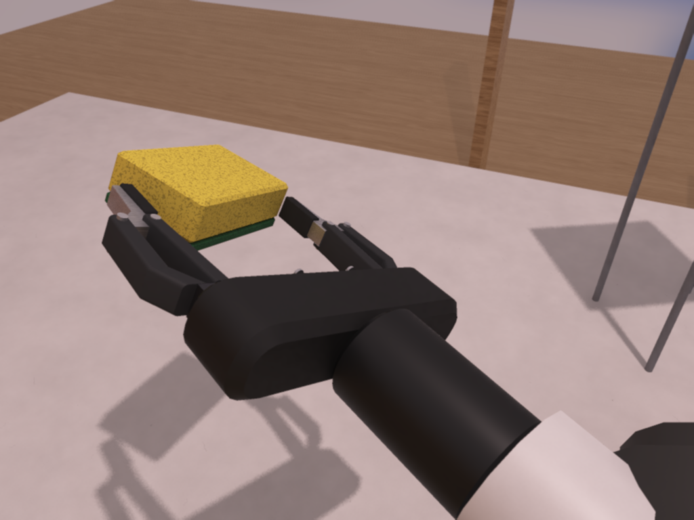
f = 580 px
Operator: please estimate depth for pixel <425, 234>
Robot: 0.735 meters.
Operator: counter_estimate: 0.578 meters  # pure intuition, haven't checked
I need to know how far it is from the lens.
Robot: 0.735 meters.
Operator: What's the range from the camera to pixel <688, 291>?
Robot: 0.491 meters.
